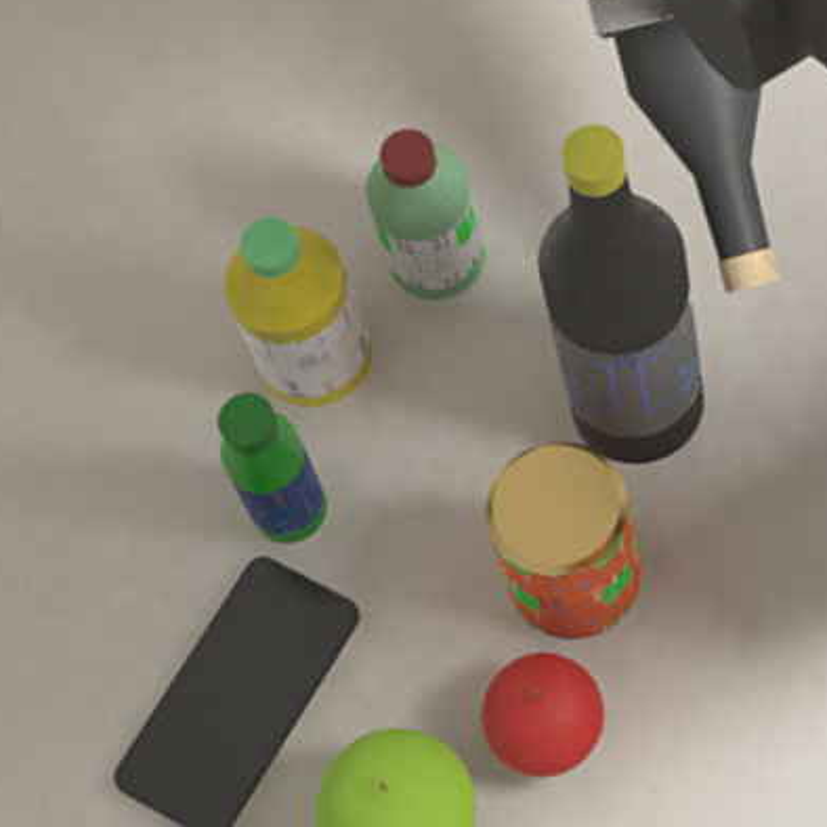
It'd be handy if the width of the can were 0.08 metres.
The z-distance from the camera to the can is 1.47 metres.
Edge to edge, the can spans 0.07 metres.
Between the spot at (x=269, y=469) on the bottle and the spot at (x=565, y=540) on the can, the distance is 0.17 metres.
